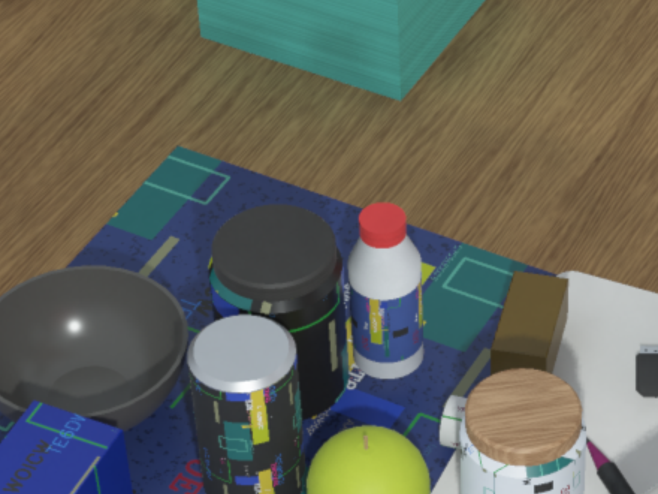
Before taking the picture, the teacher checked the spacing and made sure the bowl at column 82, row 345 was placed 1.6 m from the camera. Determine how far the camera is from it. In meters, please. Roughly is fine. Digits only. 1.6
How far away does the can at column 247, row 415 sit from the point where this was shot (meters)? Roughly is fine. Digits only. 1.4
